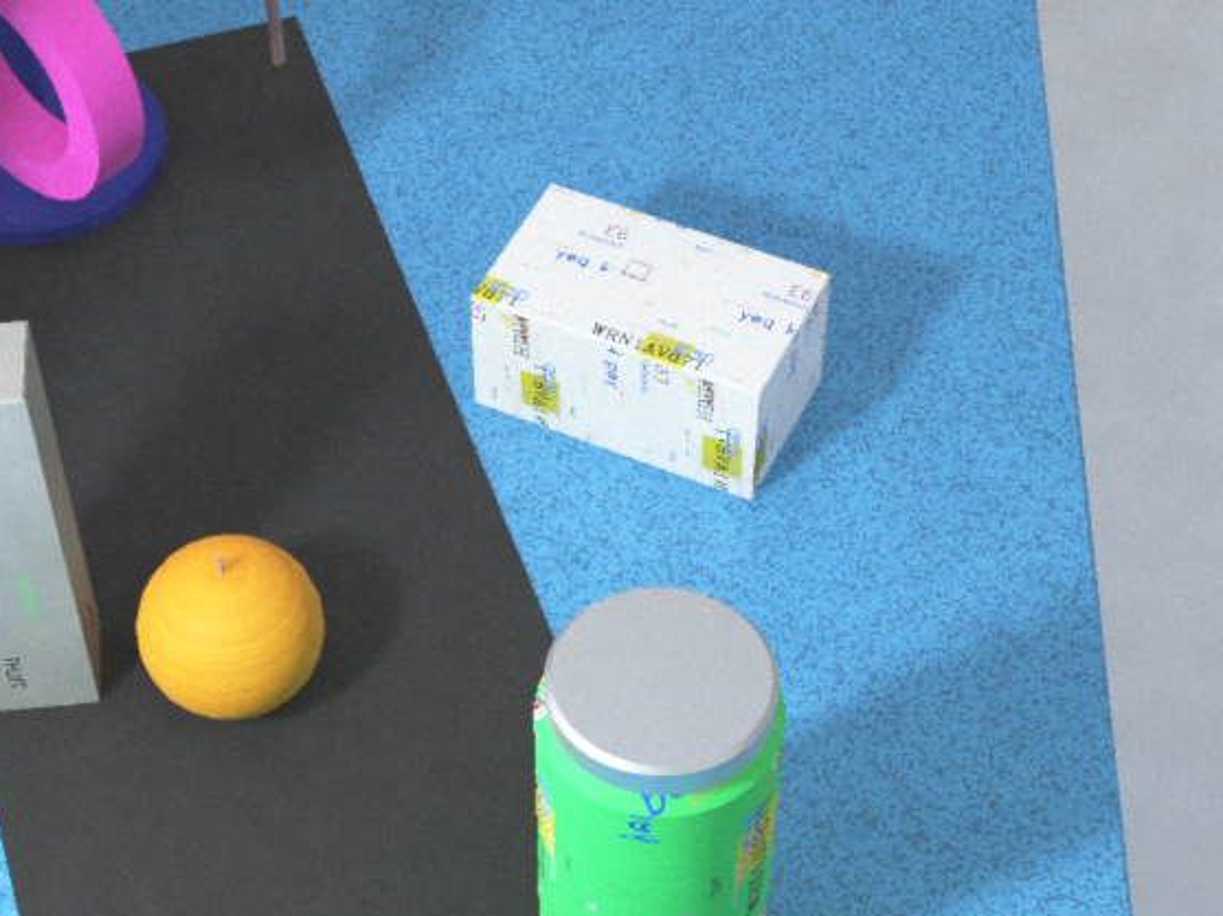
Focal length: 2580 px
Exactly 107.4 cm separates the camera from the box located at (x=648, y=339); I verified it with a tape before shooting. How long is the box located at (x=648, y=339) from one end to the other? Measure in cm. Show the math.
Distance = 107.4 cm (from the question)
Endpoints: (486, 279), (811, 395)
Apparent size = √((811 − 486)² + (395 − 279)²) = 345 px
Physical size = distance × apparent size / focal length = 107.4 × 345 / 2580 = 14.4 cm
